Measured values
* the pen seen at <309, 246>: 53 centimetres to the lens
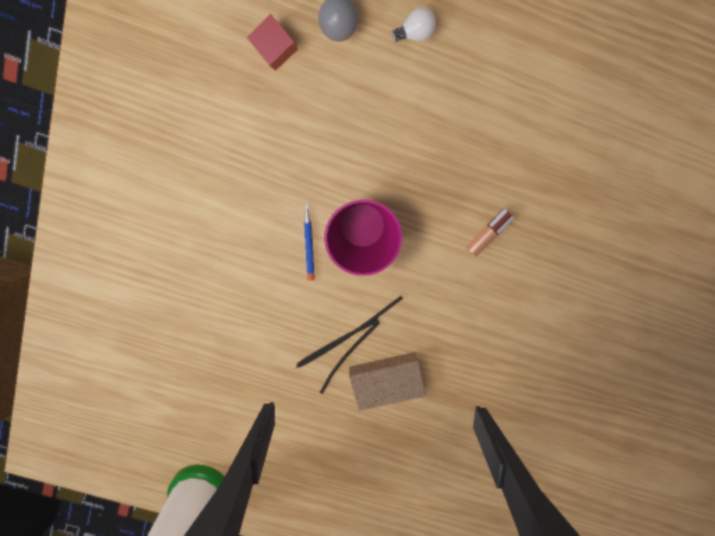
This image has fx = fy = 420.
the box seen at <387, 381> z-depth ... 56.5 centimetres
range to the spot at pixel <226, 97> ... 48.9 centimetres
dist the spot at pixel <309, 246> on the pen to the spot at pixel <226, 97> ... 19.9 centimetres
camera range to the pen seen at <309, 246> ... 53 centimetres
